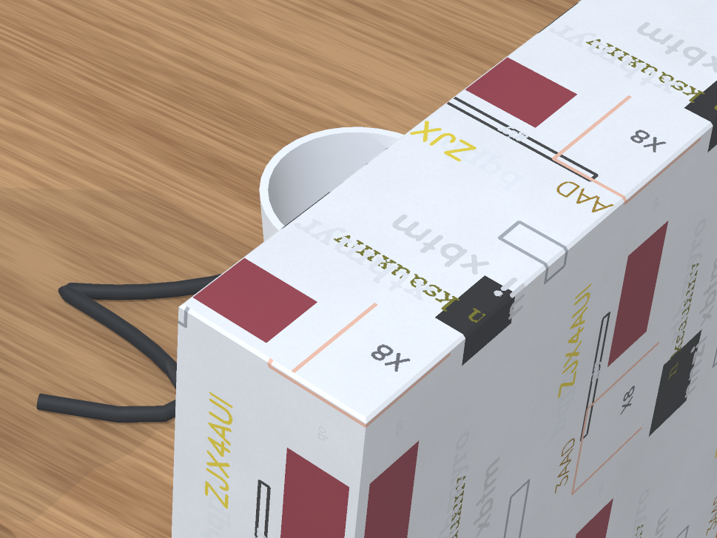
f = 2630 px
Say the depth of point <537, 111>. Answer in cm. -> 67 centimetres
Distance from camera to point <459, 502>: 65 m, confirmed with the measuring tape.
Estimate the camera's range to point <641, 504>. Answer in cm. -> 77 centimetres
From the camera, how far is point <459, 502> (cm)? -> It looks closer to 65 centimetres, so I'd double-check that 65 m.
